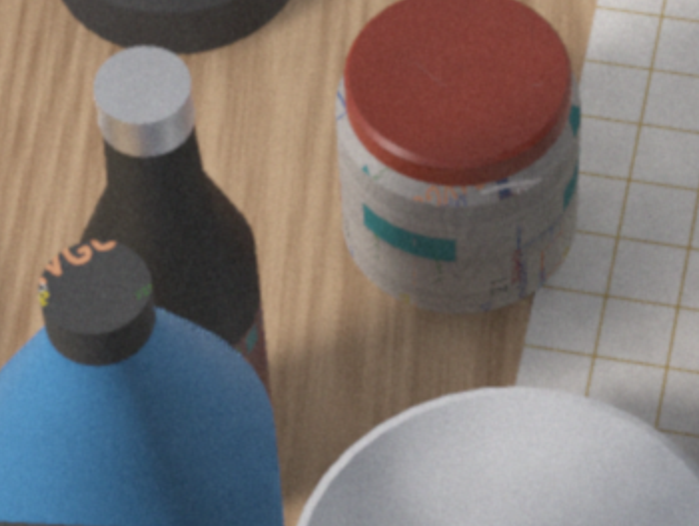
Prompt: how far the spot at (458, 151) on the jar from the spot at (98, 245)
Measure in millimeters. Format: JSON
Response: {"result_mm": 302}

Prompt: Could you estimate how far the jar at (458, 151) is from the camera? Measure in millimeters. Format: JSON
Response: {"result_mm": 1166}

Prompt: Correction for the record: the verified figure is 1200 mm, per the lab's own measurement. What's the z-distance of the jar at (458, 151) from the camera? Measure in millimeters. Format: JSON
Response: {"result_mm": 1200}

